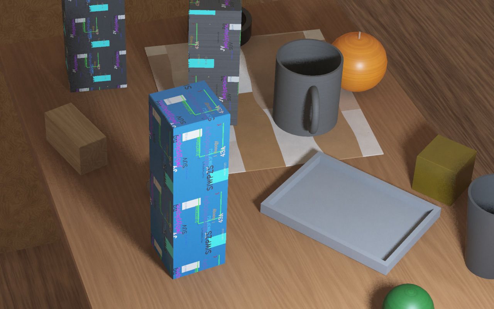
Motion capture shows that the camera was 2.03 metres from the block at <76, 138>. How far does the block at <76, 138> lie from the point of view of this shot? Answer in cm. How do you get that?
Depth ≈ 203.0 cm (given)
Answer: 203.0 cm
